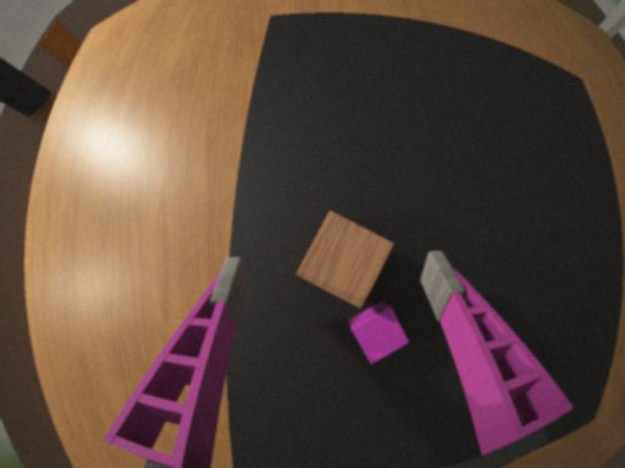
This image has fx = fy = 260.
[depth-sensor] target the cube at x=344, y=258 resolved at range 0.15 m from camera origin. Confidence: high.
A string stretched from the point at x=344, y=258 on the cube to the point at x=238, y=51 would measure 0.25 m.
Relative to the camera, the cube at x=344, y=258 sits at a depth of 0.15 m.
